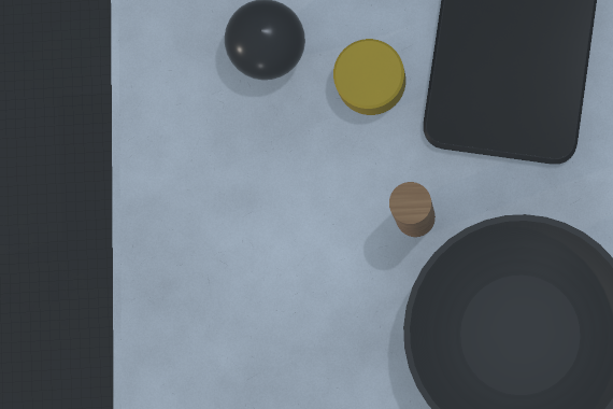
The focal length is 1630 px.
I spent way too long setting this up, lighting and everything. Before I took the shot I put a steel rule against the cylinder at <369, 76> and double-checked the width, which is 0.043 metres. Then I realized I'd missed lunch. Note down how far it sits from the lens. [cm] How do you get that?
Actual size = 4.3 cm (as stated)
Edge pixels: (333, 76), (404, 76)
Size in the image = 404 - 333 = 71 px
Distance from the camera = focal length * actual size / size in the image = 1630 * 4.3 / 71 = 98.7 cm
